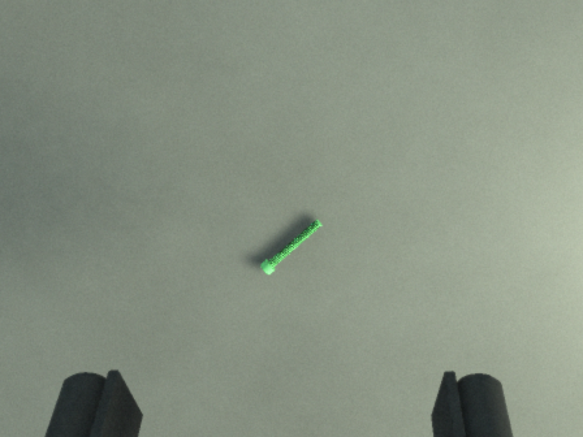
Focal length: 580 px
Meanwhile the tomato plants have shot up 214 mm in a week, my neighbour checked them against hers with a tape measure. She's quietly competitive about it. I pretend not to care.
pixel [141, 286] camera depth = 202 mm.
